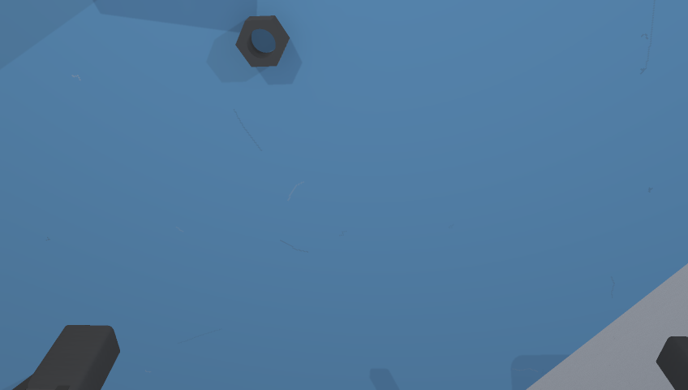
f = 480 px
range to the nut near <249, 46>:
17.2 centimetres
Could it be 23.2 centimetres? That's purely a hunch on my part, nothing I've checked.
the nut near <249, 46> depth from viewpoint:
17.2 centimetres
